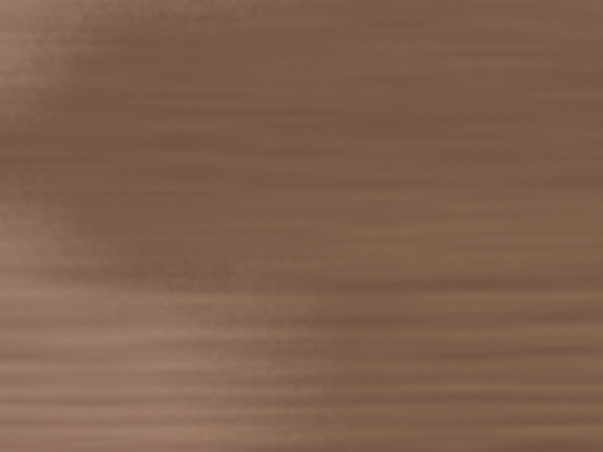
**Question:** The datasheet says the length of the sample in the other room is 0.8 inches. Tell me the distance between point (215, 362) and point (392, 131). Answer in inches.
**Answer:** approx. 1.9 inches

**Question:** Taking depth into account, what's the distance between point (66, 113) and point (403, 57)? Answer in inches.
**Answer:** approx. 2.1 inches

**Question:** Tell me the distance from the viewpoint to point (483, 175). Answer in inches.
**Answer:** approx. 8.7 inches

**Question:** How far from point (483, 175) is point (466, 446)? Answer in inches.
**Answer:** approx. 2 inches

